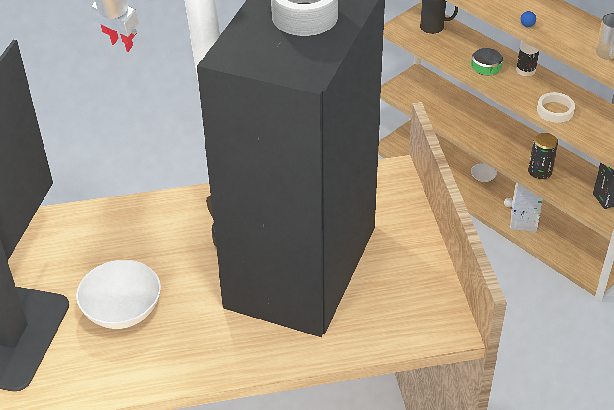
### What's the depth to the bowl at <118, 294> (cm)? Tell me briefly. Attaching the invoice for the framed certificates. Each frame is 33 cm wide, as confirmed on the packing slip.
The camera is separated from the bowl at <118, 294> by 197 cm.

